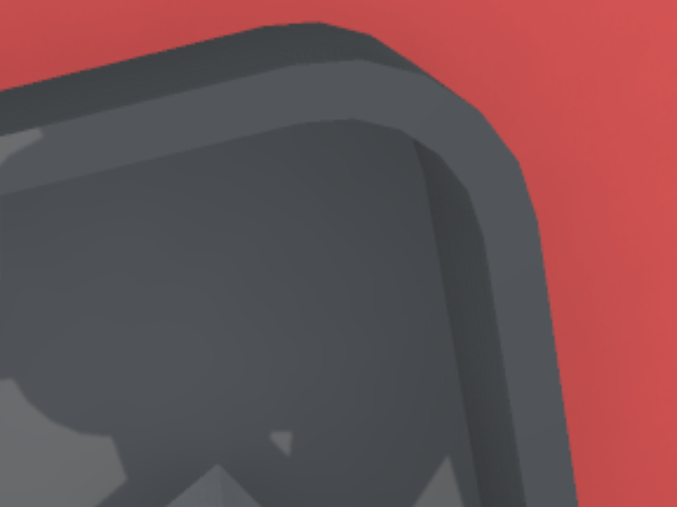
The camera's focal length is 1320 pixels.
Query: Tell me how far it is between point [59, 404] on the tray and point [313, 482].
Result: 1.5 inches
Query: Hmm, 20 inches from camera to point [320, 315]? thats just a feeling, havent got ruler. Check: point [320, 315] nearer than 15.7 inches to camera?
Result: Yes
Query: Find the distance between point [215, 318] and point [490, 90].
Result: 1.9 inches
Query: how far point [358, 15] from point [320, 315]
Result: 1.6 inches
